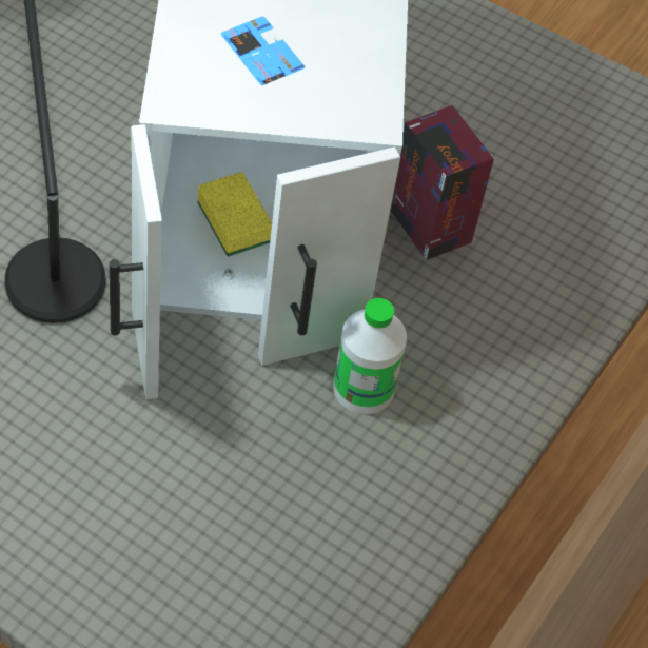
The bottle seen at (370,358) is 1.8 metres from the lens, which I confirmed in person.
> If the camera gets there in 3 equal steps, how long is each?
0.6 metres
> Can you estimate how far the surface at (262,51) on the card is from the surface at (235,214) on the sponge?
0.29 metres
